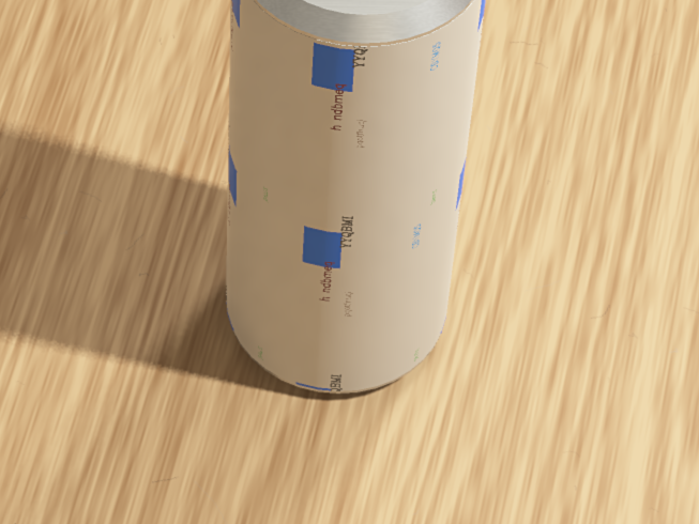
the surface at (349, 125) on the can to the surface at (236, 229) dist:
6.5 centimeters
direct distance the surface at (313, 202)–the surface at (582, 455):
10.1 centimeters
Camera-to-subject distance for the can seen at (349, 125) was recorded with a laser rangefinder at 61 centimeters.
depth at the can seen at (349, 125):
61 centimeters
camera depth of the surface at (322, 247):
64.6 centimeters
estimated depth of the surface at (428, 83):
60.6 centimeters
